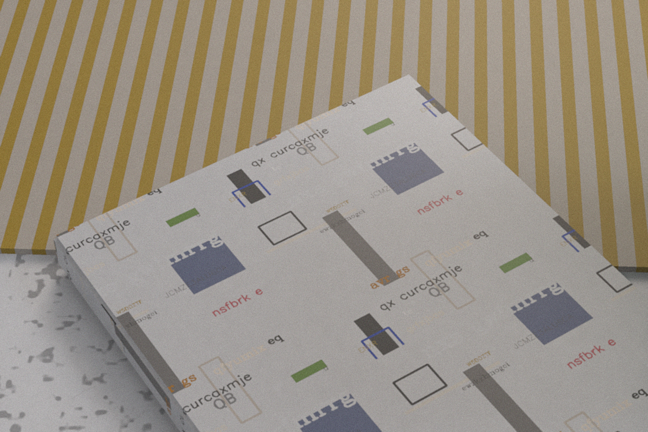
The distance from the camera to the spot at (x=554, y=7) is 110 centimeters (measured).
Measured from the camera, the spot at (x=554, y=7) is 110 centimeters away.
